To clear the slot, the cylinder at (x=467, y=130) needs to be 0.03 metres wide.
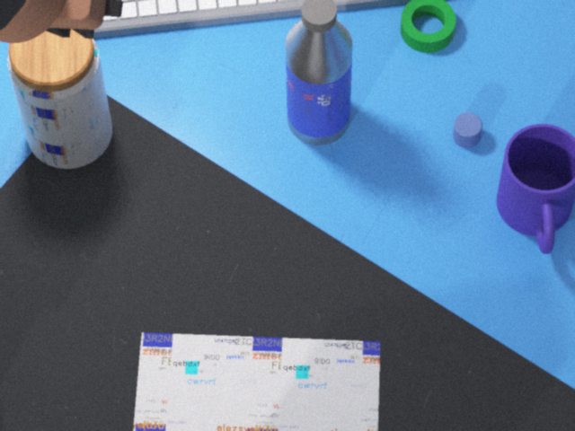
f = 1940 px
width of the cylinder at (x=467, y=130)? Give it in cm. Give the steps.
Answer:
Distance ≈ 177.7 cm
Opposite edges: (454, 128), (481, 131)
Size in the image = sqrt((481 - 454)^2 + (131 - 128)^2) = 27 px
Real size = distance * size in the image / focal length = 177.7 * 27 / 1940 = 2.5 cm
